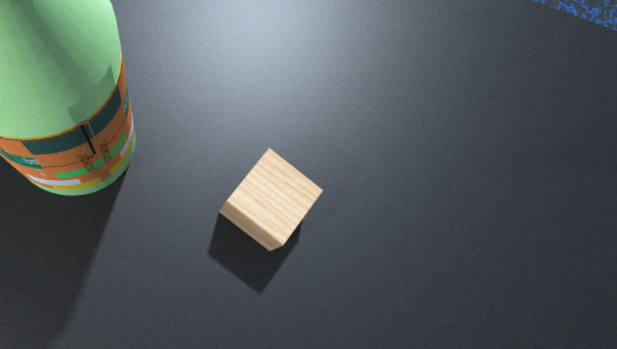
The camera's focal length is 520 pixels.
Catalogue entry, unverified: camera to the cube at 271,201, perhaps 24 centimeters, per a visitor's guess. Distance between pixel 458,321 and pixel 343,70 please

16.8 centimeters.

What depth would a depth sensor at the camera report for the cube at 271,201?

25.9 centimeters.

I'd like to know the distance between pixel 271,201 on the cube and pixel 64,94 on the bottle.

12.2 centimeters.

